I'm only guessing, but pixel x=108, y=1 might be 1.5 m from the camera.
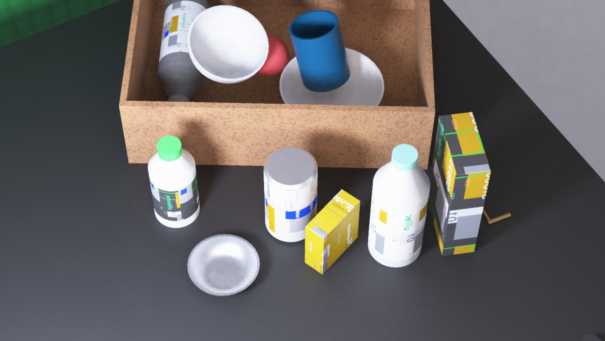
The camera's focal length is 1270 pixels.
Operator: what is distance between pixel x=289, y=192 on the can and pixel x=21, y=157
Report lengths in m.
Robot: 0.4 m
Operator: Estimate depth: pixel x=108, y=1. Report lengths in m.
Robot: 2.09 m
